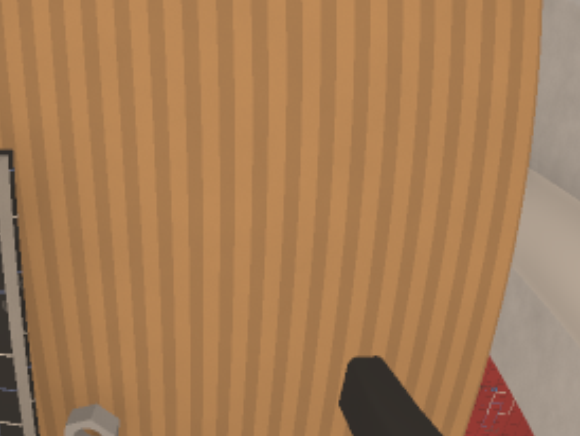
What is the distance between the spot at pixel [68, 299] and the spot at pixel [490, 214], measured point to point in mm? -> 145 mm.
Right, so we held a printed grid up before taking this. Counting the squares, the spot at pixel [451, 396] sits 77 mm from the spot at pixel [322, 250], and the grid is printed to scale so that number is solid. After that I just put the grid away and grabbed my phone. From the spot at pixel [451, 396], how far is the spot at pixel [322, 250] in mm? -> 77 mm.
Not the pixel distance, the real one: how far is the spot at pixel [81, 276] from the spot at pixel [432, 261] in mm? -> 114 mm.
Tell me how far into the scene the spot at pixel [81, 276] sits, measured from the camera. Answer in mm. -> 177 mm.
